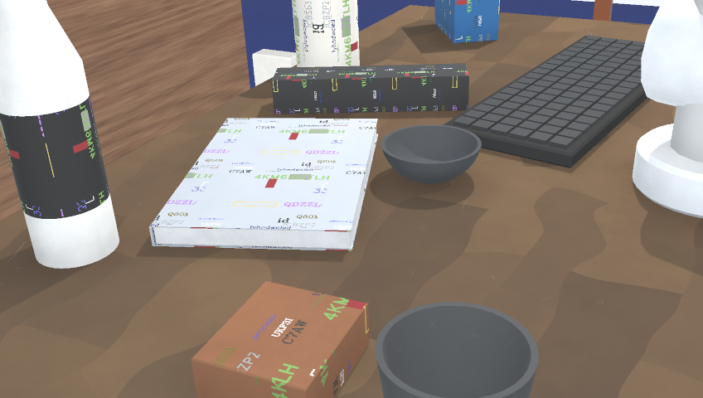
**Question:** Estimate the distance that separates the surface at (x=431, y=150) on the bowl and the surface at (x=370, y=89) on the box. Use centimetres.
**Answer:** 13.7

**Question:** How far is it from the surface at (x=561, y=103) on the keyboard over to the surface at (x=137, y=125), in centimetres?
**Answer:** 71.5

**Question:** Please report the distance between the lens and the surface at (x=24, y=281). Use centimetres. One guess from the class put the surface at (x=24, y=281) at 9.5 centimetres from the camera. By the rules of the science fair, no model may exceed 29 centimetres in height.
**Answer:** 53

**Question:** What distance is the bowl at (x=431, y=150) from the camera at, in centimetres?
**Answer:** 67.7

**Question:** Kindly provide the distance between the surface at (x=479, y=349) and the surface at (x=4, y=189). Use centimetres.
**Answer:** 84.9

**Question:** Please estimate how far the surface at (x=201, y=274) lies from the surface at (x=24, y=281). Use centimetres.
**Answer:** 12.3

